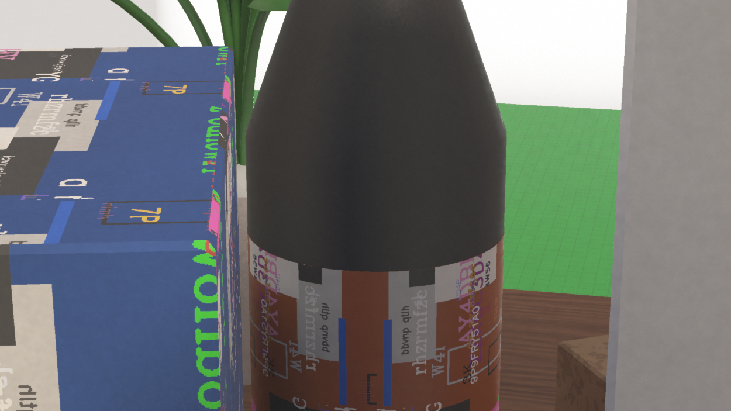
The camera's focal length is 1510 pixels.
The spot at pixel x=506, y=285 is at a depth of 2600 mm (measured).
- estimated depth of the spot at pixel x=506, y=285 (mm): 2600
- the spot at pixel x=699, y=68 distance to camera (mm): 170
